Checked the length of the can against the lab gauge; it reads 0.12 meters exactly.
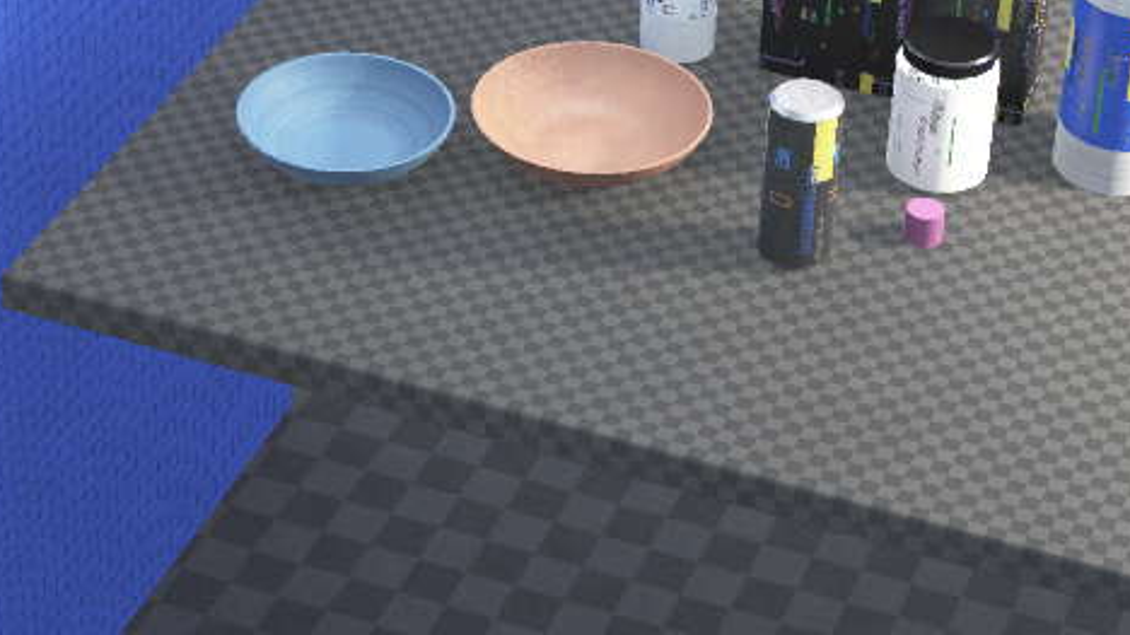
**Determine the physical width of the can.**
approximately 0.05 meters

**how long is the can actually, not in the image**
0.12 meters

